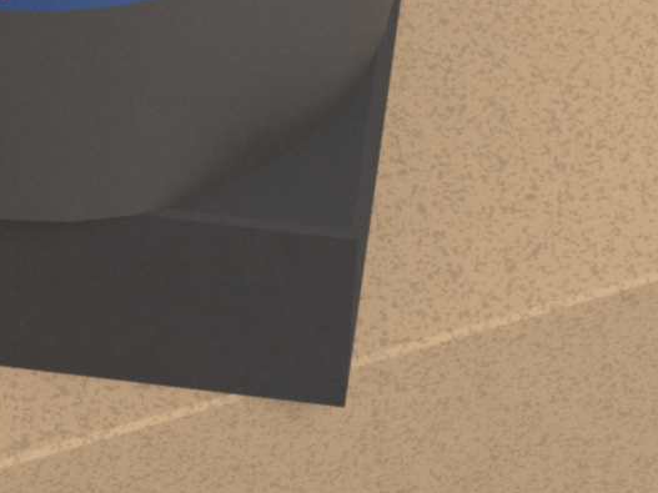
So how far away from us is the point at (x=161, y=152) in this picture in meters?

The depth is 0.365 m.

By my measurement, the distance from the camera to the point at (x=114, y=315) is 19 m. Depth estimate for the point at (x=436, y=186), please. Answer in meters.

0.427 m or so.

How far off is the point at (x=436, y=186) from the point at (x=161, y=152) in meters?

Approximately 0.072 m.

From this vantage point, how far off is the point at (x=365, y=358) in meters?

Close to 0.41 m.

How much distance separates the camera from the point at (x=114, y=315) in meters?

It looks closer to 0.392 m, so I'd double-check that 19 m.

